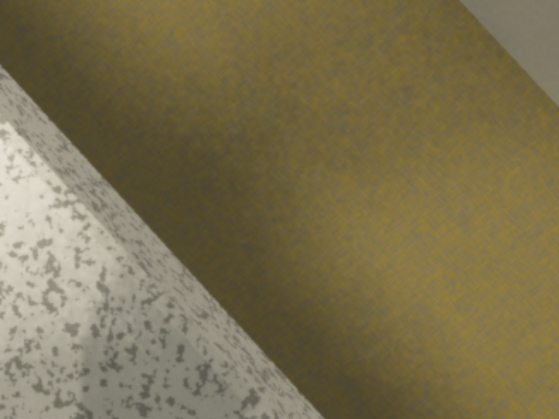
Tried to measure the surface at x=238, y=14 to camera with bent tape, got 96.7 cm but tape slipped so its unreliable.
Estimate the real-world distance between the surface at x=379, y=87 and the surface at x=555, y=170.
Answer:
About 20 cm
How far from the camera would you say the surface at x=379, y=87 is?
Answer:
About 86.7 cm
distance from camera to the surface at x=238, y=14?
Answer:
About 87.3 cm
